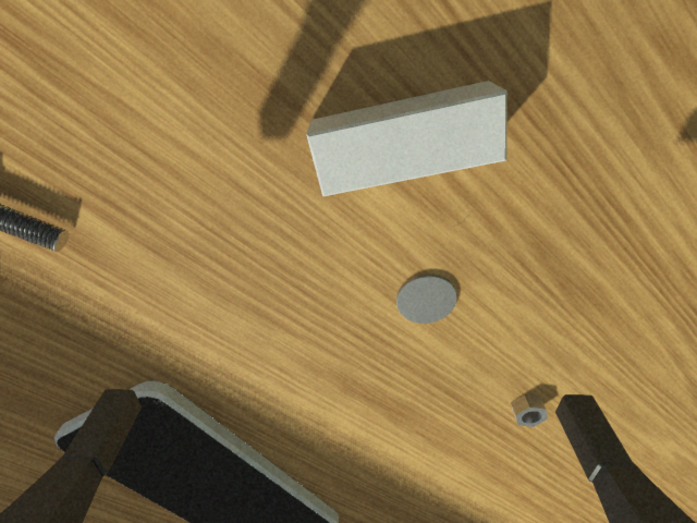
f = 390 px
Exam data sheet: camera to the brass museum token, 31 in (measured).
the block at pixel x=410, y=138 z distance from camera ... 4 in
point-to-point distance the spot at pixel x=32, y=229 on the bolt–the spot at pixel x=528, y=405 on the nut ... 8 in
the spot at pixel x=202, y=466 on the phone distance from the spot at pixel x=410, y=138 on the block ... 7 in
